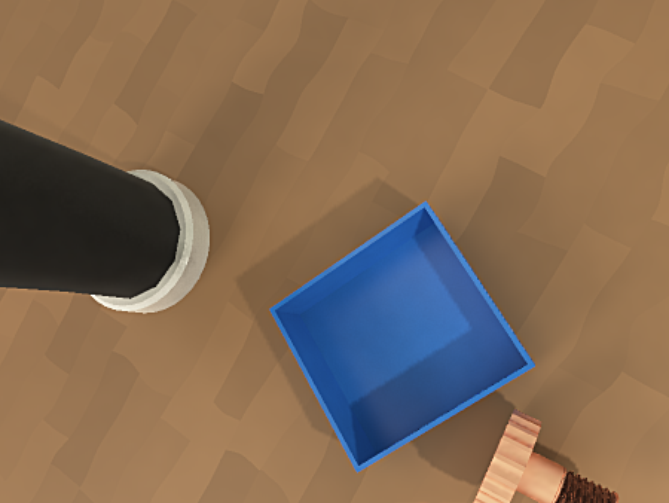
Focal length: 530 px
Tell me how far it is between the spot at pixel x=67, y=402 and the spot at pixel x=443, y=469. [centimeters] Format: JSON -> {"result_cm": 25.3}
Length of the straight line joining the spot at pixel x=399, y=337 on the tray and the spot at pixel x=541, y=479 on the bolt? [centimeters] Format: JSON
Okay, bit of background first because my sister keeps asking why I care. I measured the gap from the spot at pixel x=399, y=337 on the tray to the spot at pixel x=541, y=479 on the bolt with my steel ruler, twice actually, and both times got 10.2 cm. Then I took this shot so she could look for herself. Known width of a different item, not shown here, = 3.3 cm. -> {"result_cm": 10.2}
